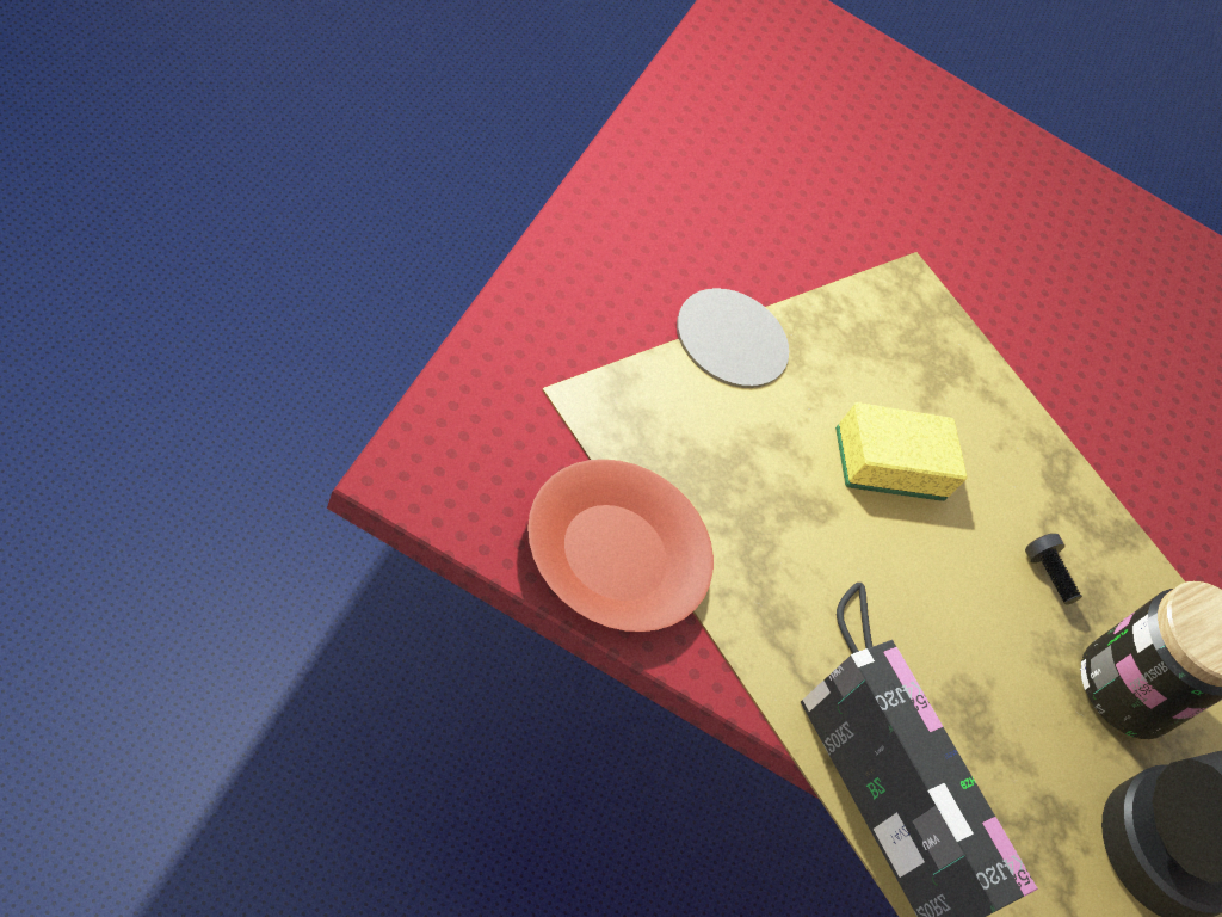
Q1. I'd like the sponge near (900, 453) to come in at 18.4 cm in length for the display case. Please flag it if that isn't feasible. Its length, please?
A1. 10.2 cm.

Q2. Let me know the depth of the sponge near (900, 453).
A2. 114.1 cm.

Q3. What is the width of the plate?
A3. 14 cm.

